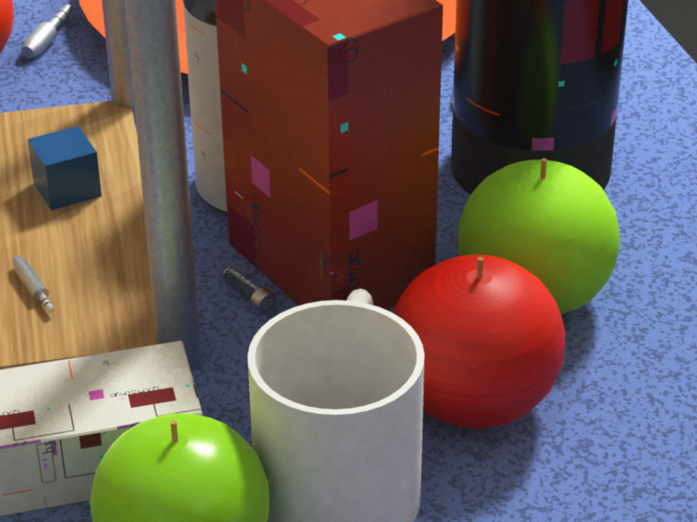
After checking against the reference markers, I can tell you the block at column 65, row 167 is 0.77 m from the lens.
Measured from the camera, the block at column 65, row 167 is 0.77 m away.
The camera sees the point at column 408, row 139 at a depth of 0.69 m.
